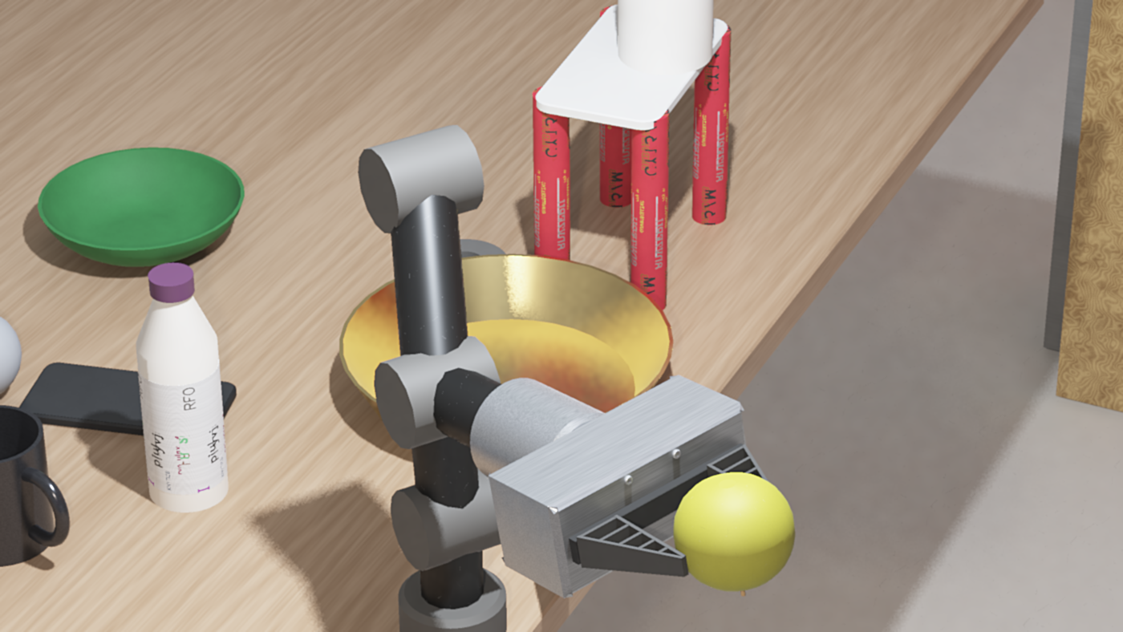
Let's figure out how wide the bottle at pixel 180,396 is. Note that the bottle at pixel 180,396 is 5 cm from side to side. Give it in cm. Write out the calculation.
True size = 5.0 cm (your figure)
So the width is 5.0 cm.
